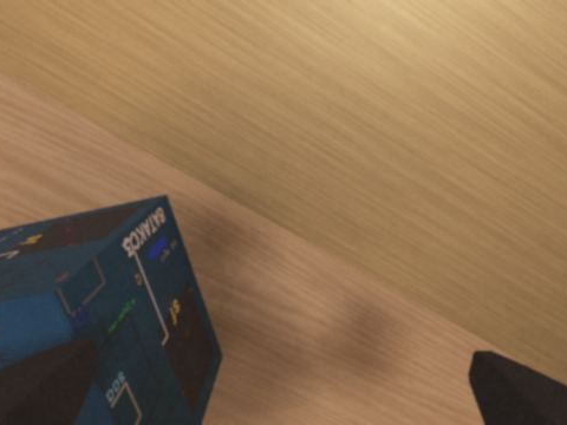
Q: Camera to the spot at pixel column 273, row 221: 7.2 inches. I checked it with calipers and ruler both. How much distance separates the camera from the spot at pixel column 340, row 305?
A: 7.7 inches
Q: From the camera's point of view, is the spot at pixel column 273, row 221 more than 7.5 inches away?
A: no
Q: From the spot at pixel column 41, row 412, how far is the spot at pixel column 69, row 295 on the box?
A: 1.5 inches
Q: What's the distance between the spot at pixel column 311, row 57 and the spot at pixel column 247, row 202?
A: 2.7 inches
